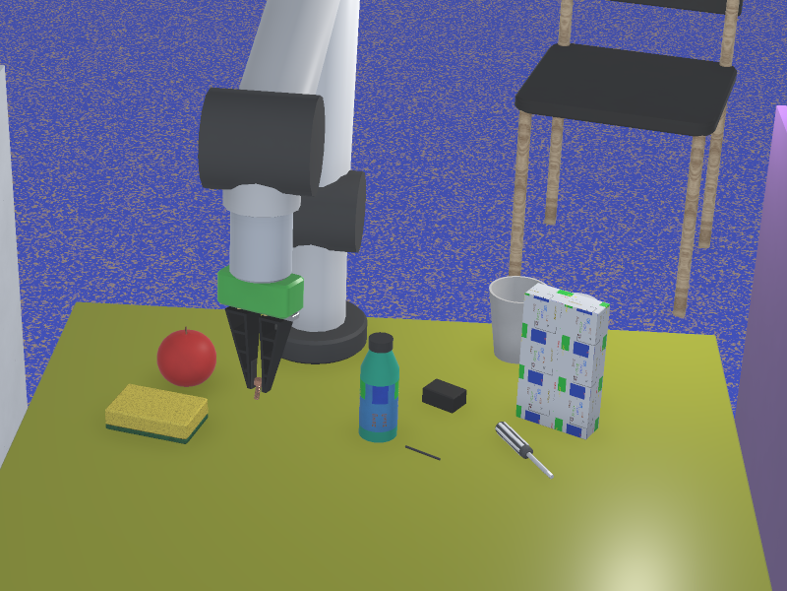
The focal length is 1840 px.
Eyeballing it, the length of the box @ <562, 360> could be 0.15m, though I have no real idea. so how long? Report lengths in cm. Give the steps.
Distance from the camera ≈ 228.2 cm
Endpoints: (555, 429), (568, 291)
Size in the image = √((568 − 555)² + (429 − 291)²) = 139 px
True size = distance from the camera × size in the image ÷ focal length = 228.2 × 139 ÷ 1840 = 17.2 cm
